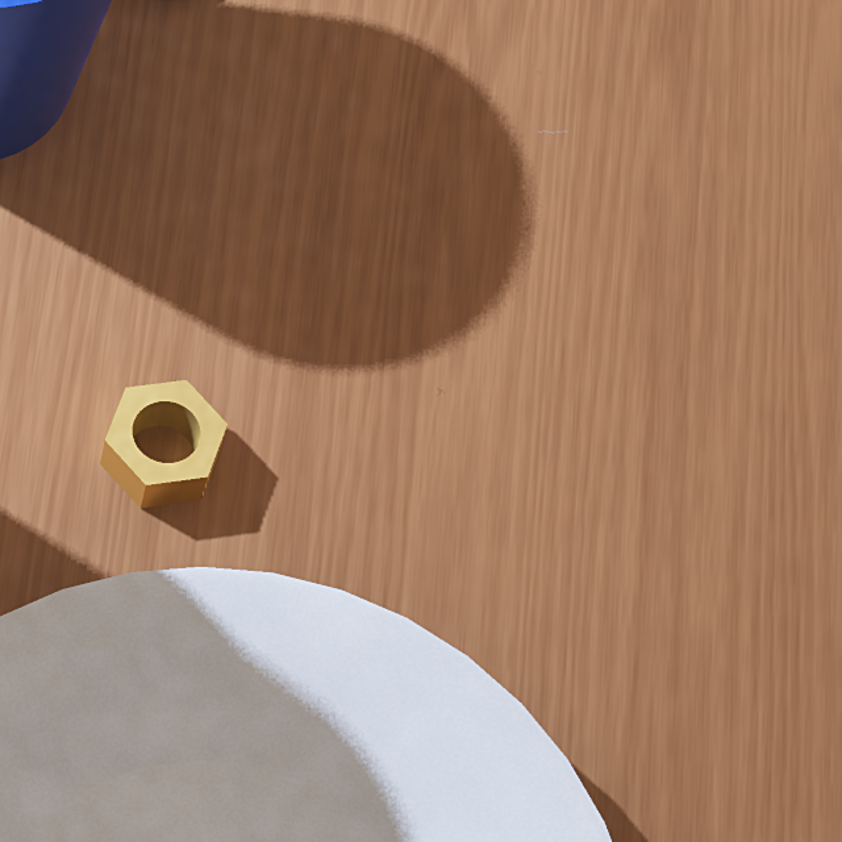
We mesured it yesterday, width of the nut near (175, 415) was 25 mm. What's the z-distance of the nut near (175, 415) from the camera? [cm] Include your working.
True size = 2.5 cm (from the question)
Edges: (110, 424), (214, 463)
Size in the image = √((214 - 110)² + (463 - 424)²) = 111 px
Focal length ≈ 2930 px
Depth = focal length × true size / size in the image = 2930 × 2.5 / 111 = 66.0 cm
